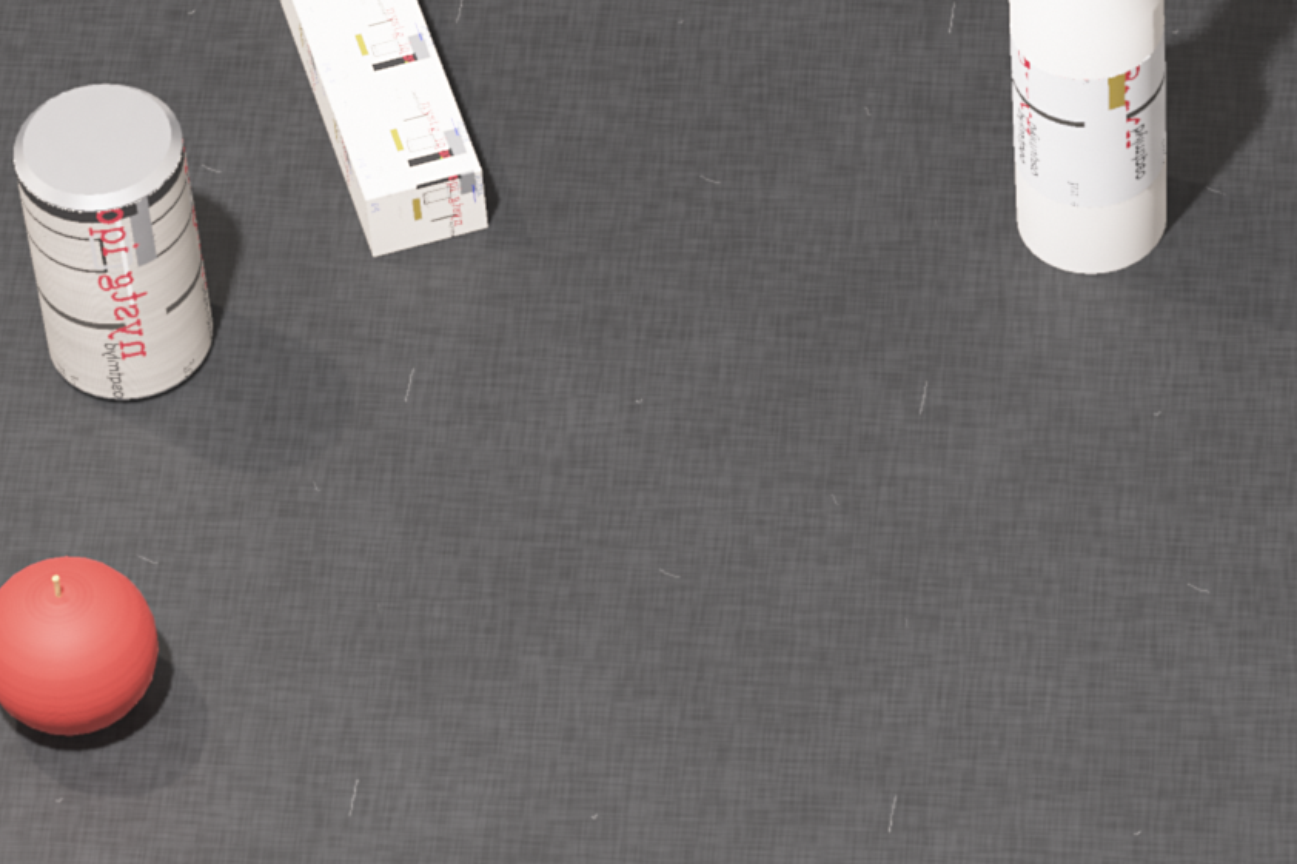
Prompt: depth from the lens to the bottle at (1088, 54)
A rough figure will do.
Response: about 286cm

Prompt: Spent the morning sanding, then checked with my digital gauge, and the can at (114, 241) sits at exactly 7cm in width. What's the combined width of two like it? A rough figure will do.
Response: 14cm

